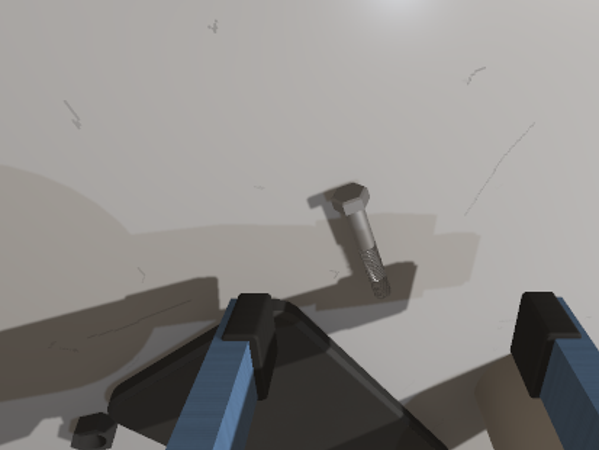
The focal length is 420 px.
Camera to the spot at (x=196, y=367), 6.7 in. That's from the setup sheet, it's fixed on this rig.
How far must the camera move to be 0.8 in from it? 5.9 in
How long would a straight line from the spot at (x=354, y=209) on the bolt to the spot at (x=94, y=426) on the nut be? 5.7 in
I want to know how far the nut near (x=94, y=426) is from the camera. 7.4 in
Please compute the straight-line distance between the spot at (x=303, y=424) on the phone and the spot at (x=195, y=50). 6.6 in
